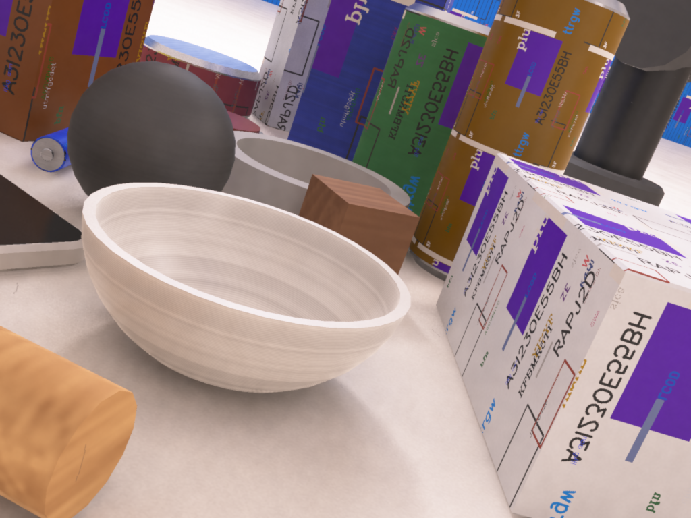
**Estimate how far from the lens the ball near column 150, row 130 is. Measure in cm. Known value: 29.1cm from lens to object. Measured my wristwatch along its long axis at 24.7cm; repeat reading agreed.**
No need to estimate: it's 29.1cm.

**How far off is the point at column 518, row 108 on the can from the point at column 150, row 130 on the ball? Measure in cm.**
I get 17.4cm.

